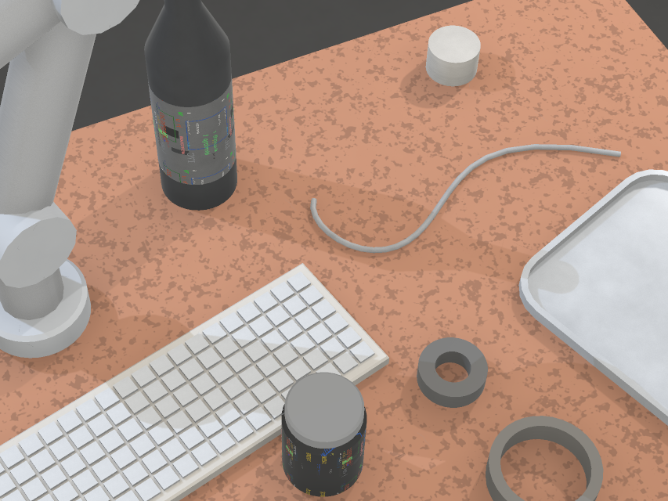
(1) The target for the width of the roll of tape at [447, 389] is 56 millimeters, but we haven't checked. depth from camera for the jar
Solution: About 1054 millimeters.
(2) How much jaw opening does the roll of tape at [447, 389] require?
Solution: About 60 millimeters.
